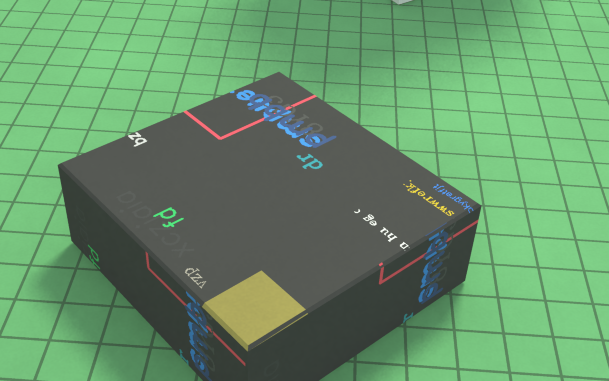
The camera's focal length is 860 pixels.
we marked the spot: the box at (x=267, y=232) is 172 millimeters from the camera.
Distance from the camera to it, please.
172 millimeters.
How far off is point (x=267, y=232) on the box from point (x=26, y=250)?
63 millimeters
